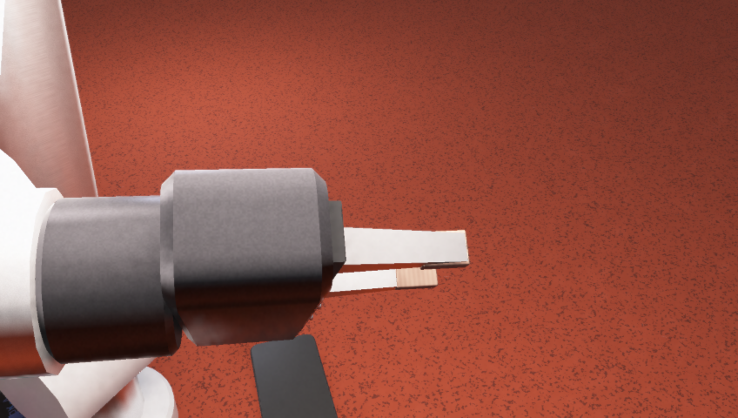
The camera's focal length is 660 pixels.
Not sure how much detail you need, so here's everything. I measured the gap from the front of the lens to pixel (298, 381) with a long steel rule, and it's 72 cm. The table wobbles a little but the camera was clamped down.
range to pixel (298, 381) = 72 cm.
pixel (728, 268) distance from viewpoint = 89 cm.
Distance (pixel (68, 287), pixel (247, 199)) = 8 cm.
